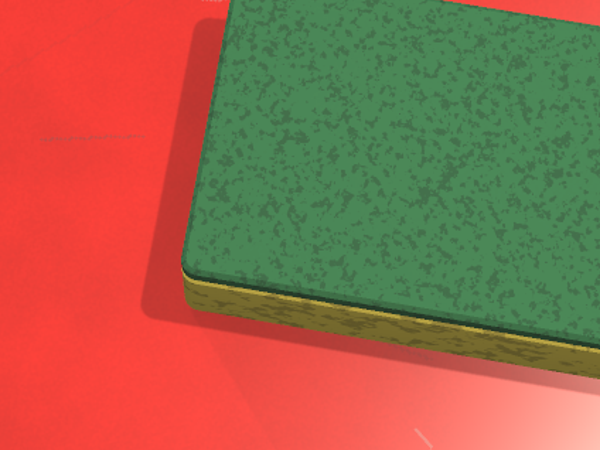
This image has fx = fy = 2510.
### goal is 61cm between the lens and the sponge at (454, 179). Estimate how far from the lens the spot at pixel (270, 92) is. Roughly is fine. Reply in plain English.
The spot at pixel (270, 92) sits about 51cm away.

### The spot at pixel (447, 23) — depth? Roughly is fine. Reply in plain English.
About 51cm from the camera.

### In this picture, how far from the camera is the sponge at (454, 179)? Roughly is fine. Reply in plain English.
The sponge at (454, 179) sits about 50cm away.

